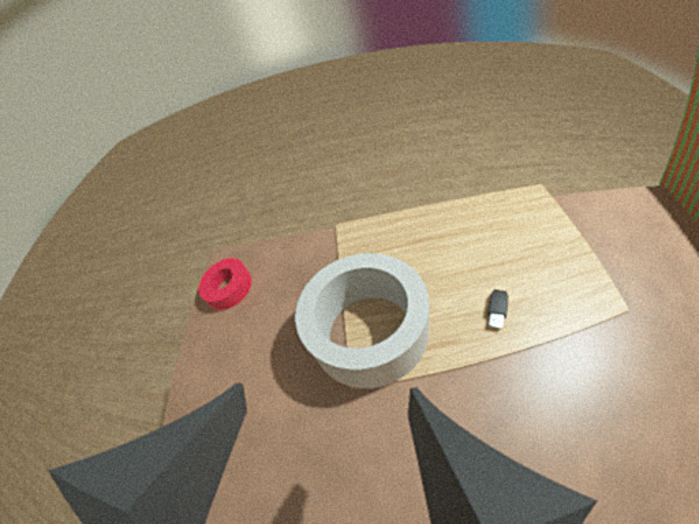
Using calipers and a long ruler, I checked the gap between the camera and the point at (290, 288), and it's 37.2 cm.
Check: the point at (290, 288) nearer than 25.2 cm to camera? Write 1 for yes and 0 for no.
0
